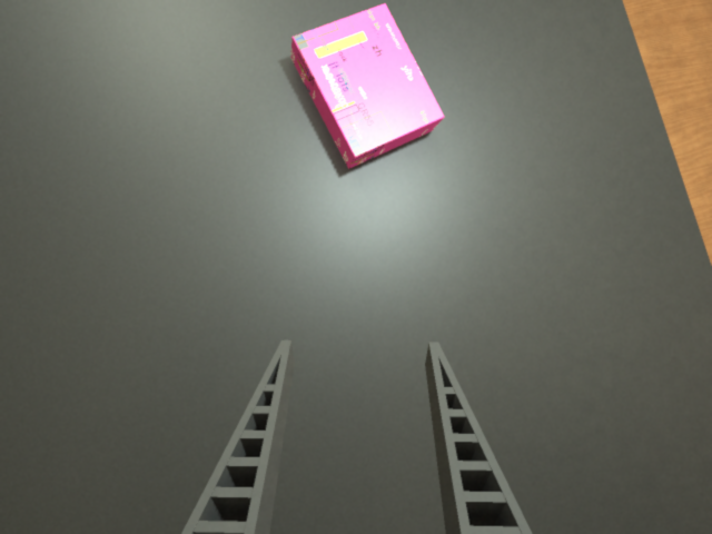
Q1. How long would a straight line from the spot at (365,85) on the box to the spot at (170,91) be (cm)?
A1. Around 16.3 centimetres.

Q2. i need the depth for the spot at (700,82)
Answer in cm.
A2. About 130.6 centimetres from the camera.

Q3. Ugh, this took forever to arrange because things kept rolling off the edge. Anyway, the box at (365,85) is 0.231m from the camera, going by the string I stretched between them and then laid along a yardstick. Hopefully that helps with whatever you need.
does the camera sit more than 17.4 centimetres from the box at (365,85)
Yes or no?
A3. Yes

